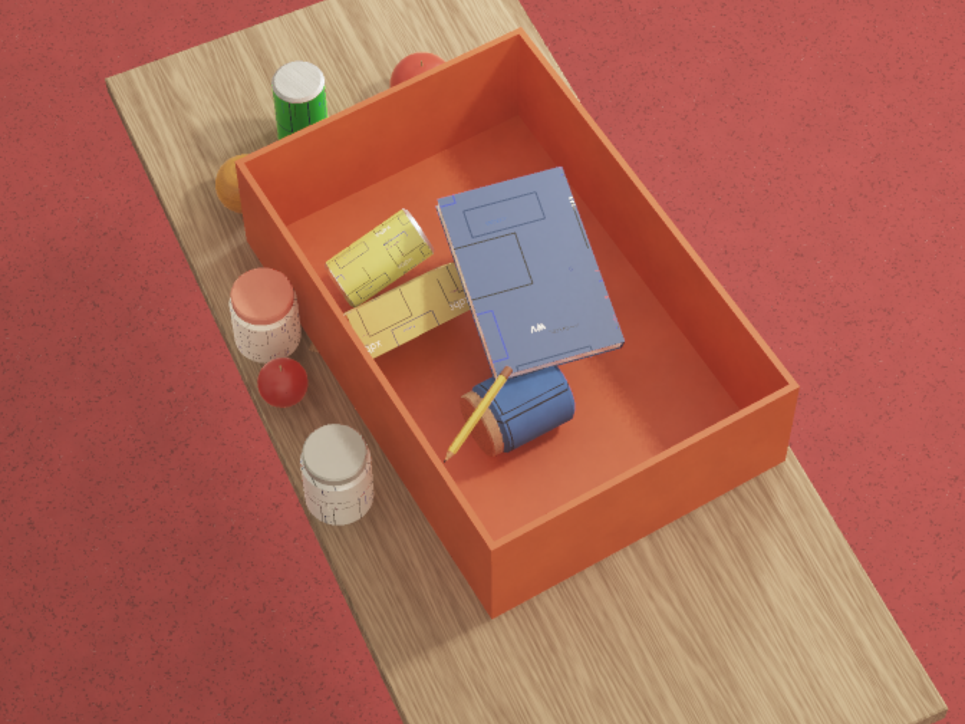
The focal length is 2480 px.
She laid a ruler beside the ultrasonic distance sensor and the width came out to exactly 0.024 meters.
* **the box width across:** 0.06 meters
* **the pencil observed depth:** 2.82 meters
